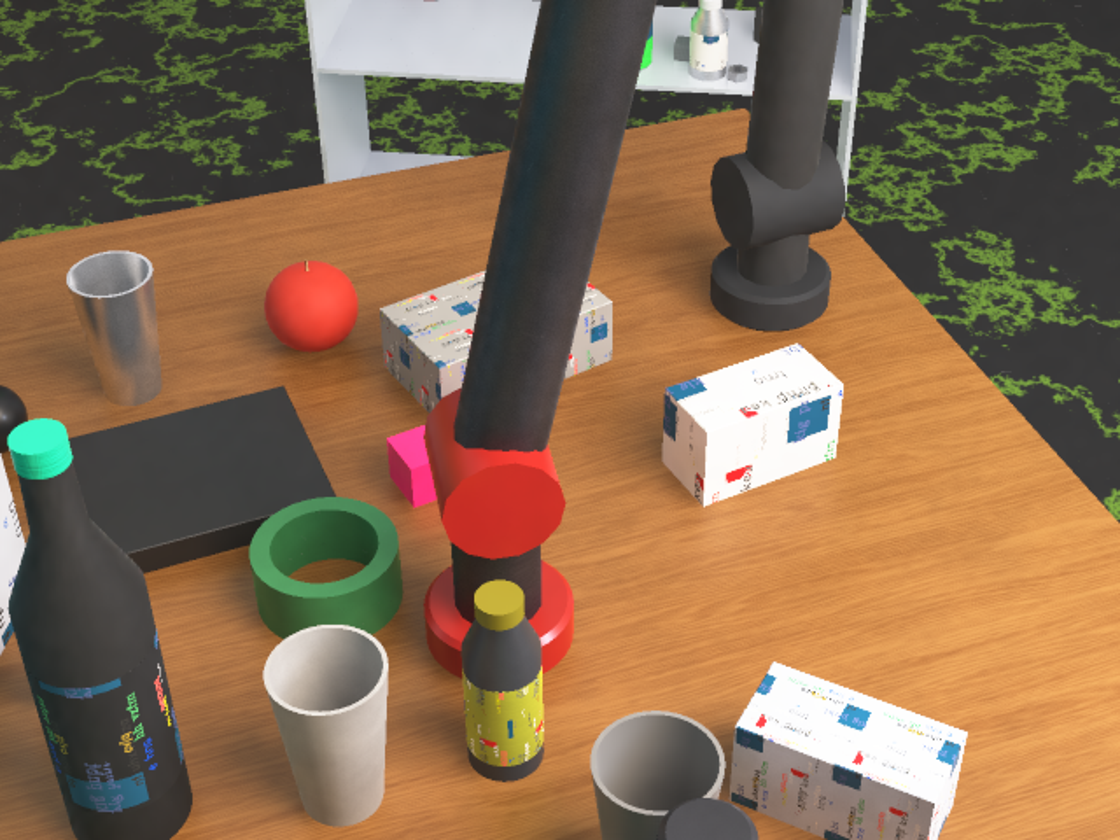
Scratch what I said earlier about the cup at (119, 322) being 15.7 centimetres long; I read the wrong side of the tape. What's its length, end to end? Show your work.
Depth ≈ 139.5 cm
Edges: (101, 252), (151, 400)
Span in the image = √((151 − 101)² + (400 − 252)²) = 156 px
Focal length ≈ 1720 px
Physical span = depth × span in the image / focal length = 139.5 × 156 / 1720 = 12.7 cm
